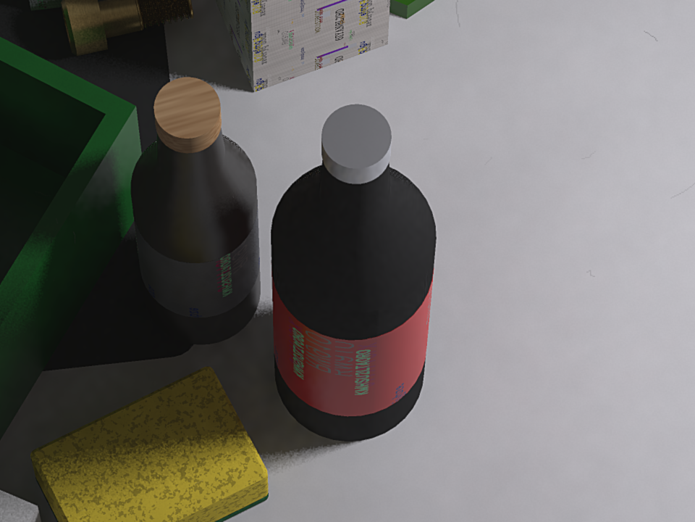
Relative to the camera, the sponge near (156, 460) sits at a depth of 172 centimetres.
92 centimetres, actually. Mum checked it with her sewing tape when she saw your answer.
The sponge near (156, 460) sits 92 centimetres from the camera.
